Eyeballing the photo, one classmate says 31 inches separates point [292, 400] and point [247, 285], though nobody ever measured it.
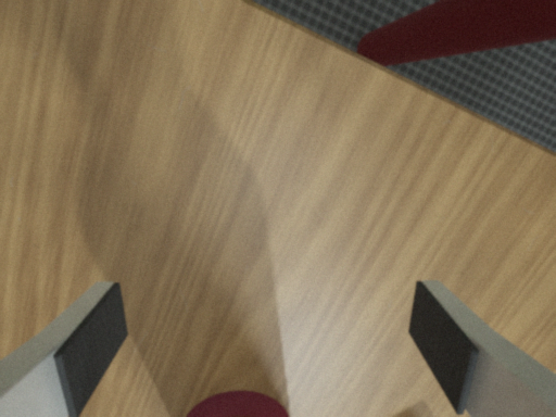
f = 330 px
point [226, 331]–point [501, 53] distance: 43.6 inches.
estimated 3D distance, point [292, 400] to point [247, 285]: 3.2 inches.
